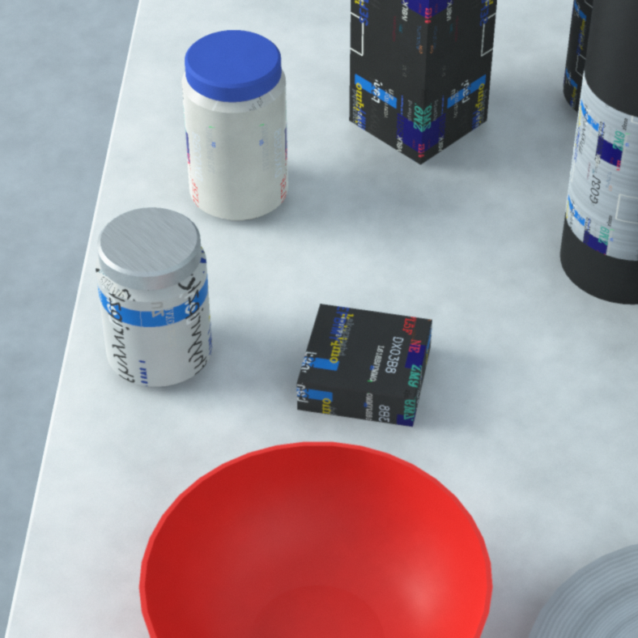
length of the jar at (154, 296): 4.4in
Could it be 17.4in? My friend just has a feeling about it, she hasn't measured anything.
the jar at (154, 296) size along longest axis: 4.4in
